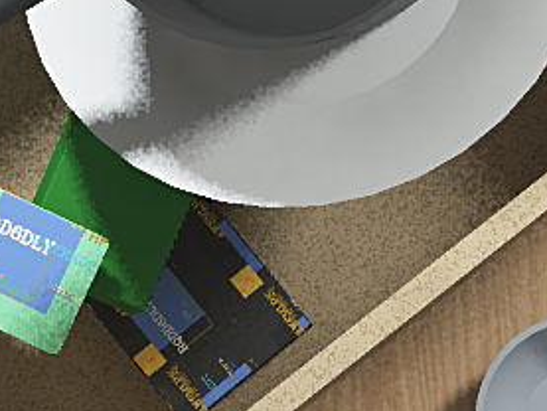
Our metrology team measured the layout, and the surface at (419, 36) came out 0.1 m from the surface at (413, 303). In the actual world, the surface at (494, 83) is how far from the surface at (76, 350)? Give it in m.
~0.2 m
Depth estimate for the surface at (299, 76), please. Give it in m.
~1.6 m
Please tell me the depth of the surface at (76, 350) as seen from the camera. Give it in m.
~1.7 m
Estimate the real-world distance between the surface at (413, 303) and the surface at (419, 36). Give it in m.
0.1 m
